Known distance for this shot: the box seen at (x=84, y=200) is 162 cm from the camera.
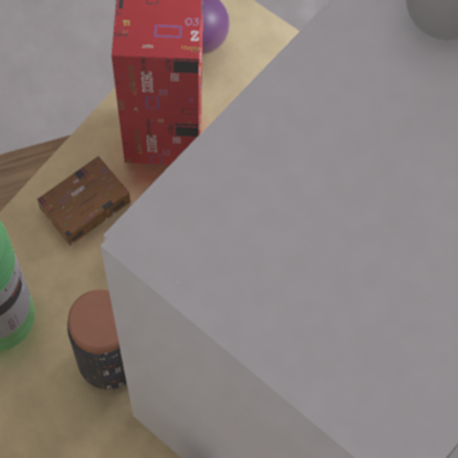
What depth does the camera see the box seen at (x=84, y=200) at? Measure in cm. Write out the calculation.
Distance = 162.0 cm (from the question)
There's nothing to calculate: the depth is 162.0 cm.
